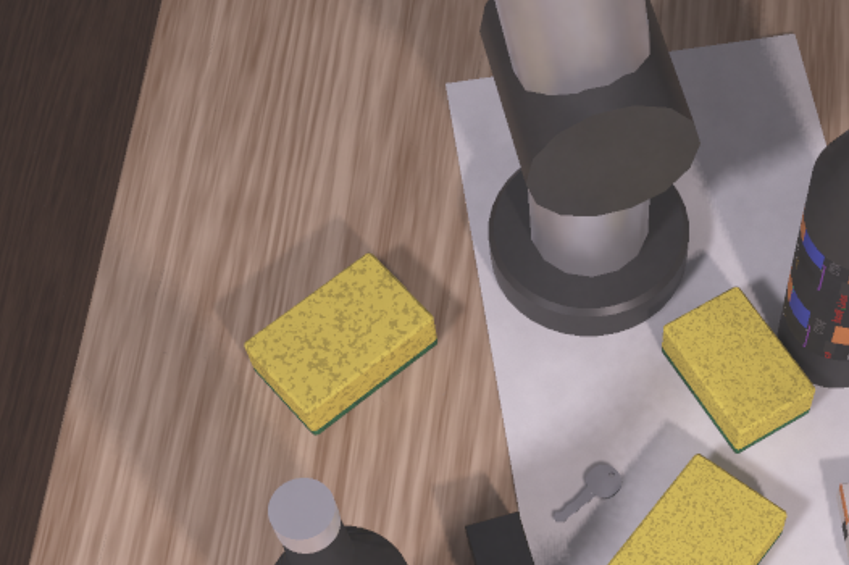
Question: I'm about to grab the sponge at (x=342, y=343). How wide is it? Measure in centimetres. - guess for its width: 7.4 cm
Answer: 7.5

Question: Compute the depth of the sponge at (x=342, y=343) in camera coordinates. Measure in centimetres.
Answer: 104.8

